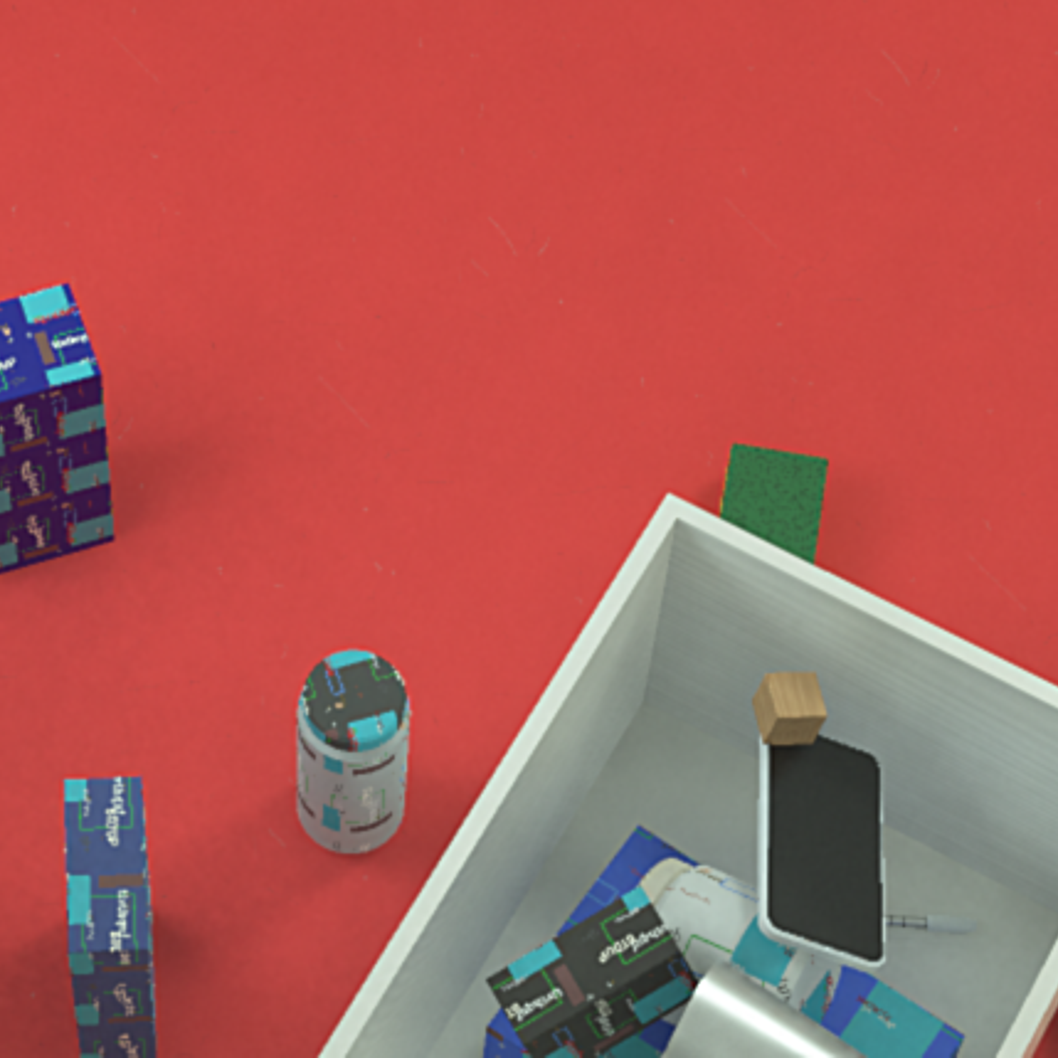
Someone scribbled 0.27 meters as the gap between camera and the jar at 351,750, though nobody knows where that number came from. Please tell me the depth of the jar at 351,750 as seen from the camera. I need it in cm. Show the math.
True size: about 5.8 cm
Endpoints: (300, 750), (406, 753)
Size in pixels = sqrt((406 - 300)^2 + (753 - 750)^2) = 106 px
Focal length: about 3820 px
Depth = focal length * true size / size in pixels = 3820 * 5.8 / 106 = 209.0 cm
